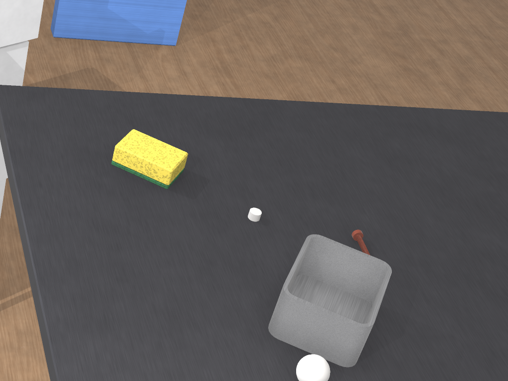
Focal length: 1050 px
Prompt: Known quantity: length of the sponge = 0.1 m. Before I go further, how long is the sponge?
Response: It's 0.1 m long.

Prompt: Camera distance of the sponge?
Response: The depth is 1.47 m.

